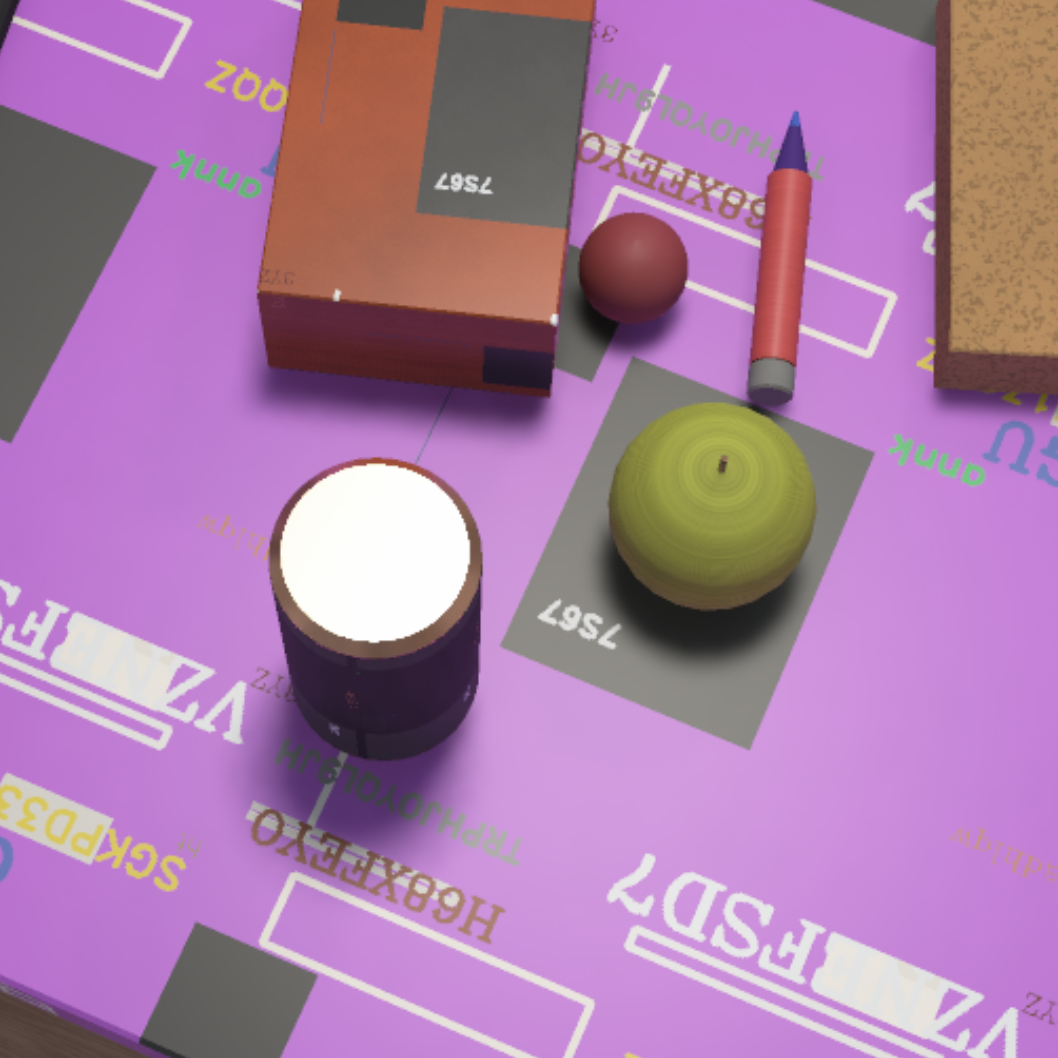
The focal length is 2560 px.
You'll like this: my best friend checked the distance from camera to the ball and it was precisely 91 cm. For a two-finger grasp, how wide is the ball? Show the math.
Distance ≈ 91.0 cm (as stated)
Edge pixels: (593, 307), (671, 229)
Size in pixels = √((671 − 593)² + (307 − 229)²) = 110 px
Real size = distance × size in pixels / focal length = 91.0 × 110 / 2560 = 3.9 cm
